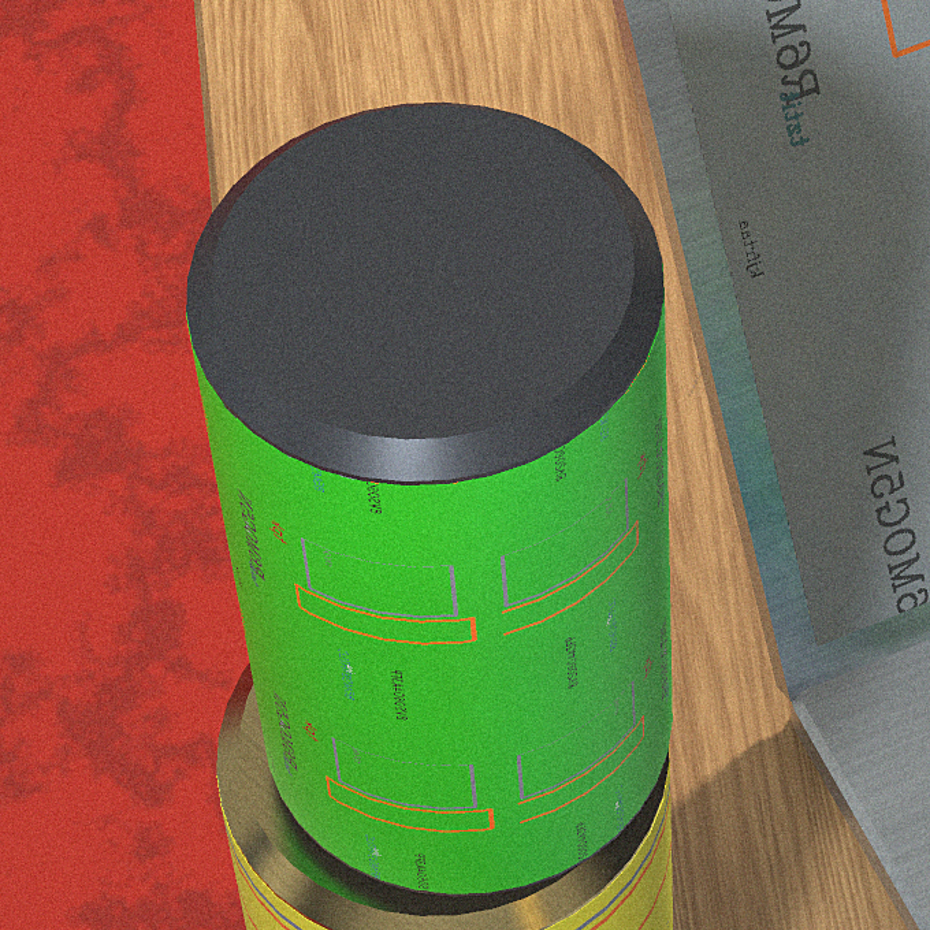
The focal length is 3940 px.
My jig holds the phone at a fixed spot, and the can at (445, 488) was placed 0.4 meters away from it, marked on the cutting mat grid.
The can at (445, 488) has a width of 0.049 meters.
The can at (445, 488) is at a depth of 0.4 meters.
